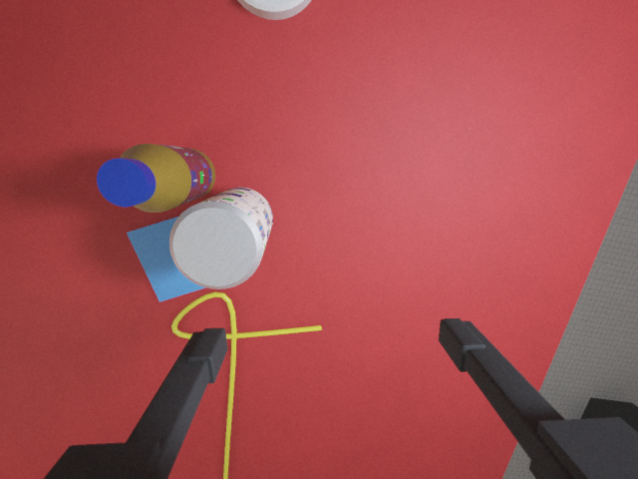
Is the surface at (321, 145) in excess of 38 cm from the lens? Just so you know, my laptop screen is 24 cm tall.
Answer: no
